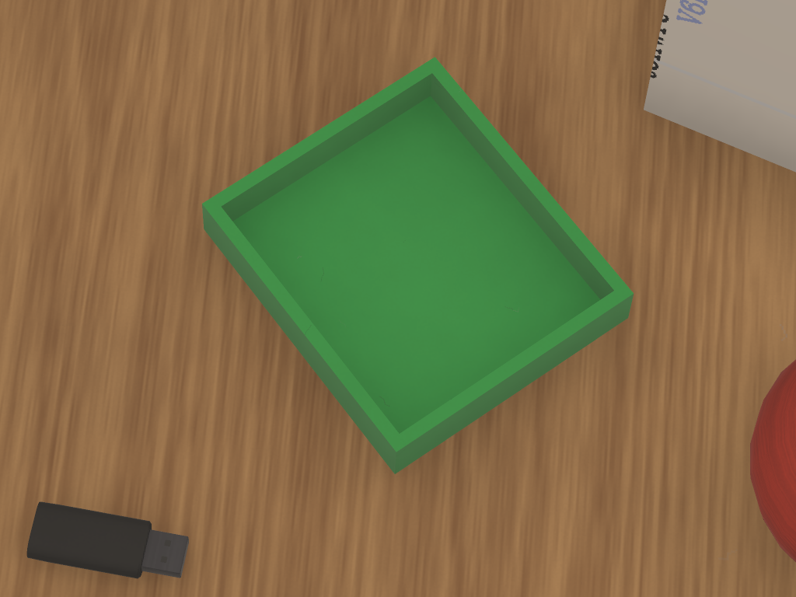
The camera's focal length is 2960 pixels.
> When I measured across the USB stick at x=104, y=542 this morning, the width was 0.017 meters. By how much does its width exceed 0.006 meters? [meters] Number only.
0.011
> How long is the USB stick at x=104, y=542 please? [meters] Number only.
0.046
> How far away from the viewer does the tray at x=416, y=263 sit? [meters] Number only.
0.913
